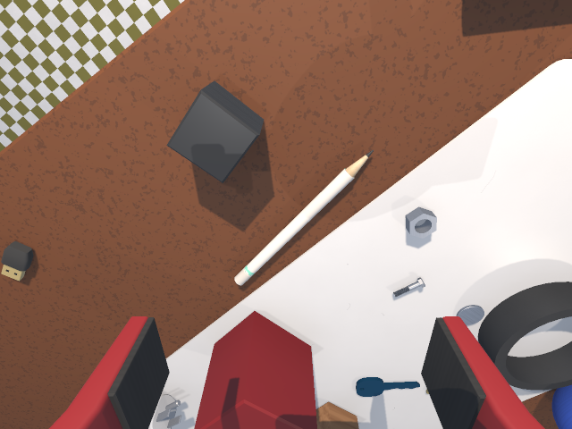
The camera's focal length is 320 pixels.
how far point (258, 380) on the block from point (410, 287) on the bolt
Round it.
12 cm.
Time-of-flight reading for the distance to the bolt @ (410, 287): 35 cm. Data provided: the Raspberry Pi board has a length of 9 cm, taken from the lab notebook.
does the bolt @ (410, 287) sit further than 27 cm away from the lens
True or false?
True.
